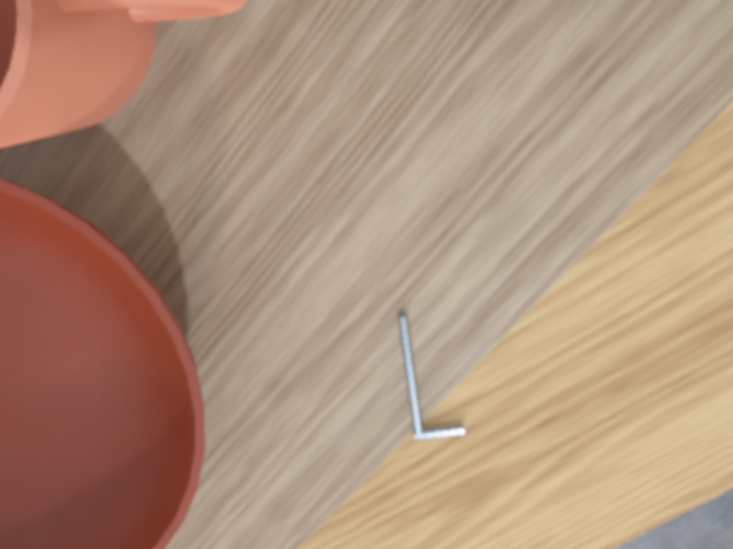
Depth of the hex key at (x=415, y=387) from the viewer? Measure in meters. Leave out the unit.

0.25

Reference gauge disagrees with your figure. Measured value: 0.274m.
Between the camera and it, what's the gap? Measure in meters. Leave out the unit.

0.274

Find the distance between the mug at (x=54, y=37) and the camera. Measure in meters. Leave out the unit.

0.169

